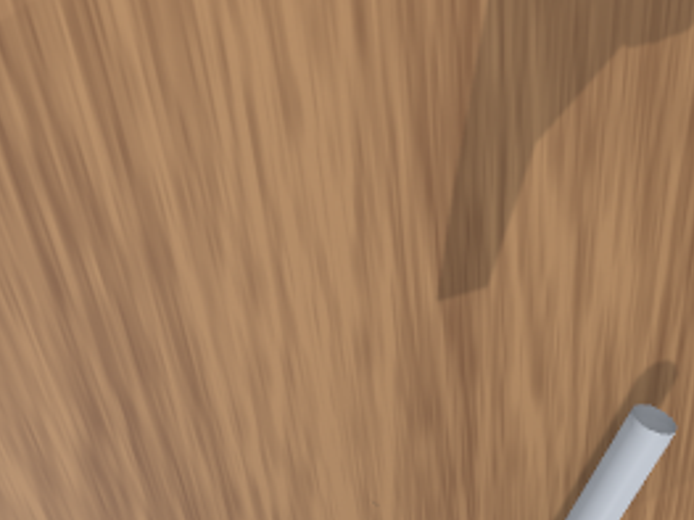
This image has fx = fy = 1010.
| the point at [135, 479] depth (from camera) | 14 cm |
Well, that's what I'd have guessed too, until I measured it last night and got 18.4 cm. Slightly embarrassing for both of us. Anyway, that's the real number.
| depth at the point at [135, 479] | 18.4 cm |
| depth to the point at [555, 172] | 17.2 cm |
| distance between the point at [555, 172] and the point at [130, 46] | 7.3 cm |
